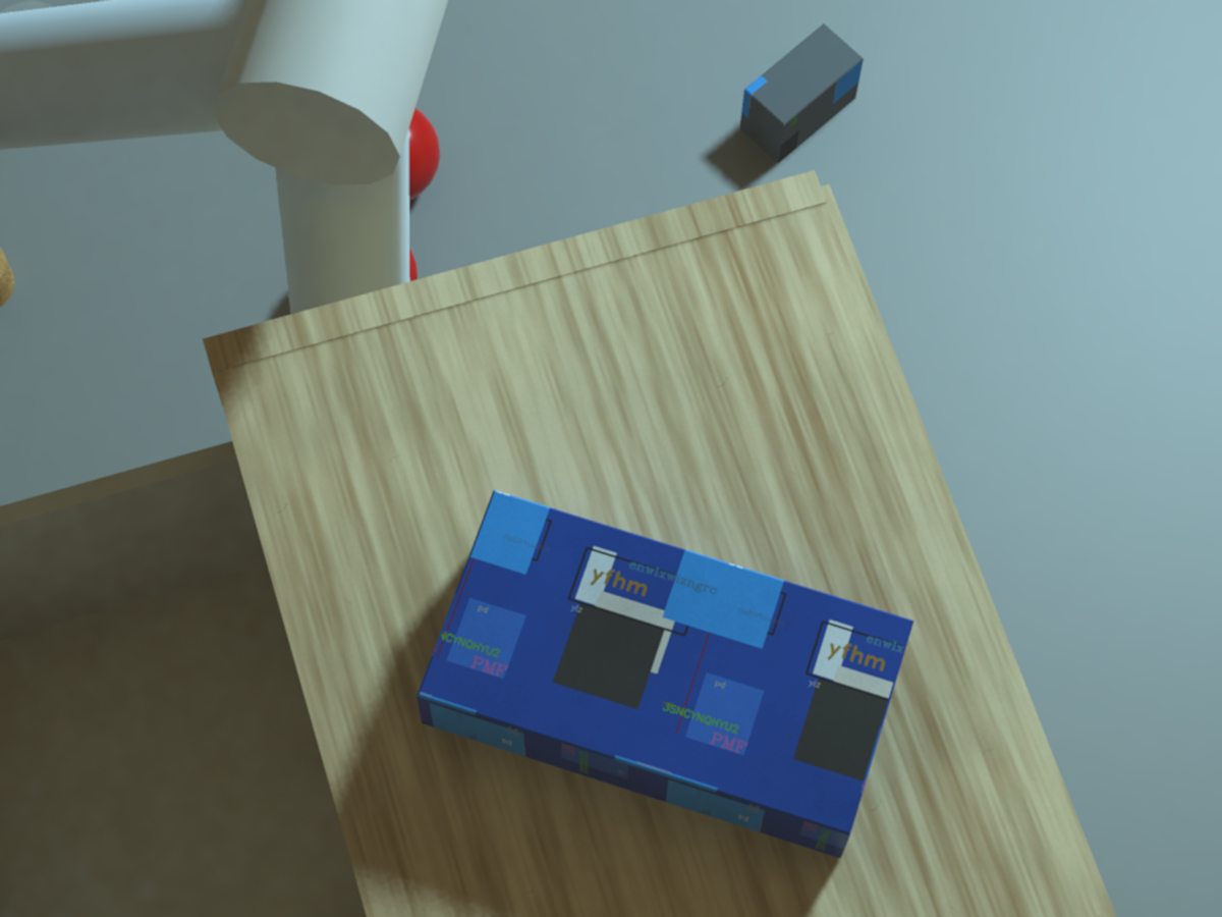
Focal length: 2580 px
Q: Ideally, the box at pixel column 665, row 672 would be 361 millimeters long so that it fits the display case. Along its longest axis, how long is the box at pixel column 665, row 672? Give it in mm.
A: 152 millimeters.
